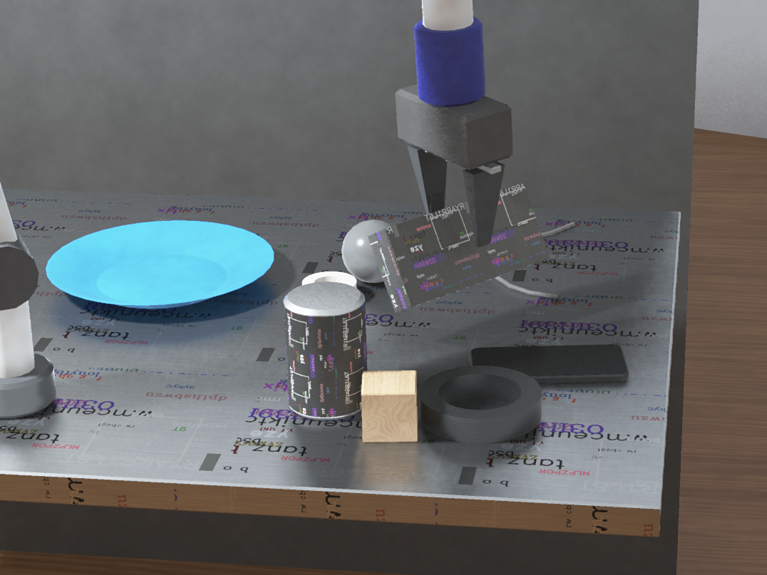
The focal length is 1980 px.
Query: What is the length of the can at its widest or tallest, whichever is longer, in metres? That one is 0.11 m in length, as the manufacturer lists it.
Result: 0.11 m.
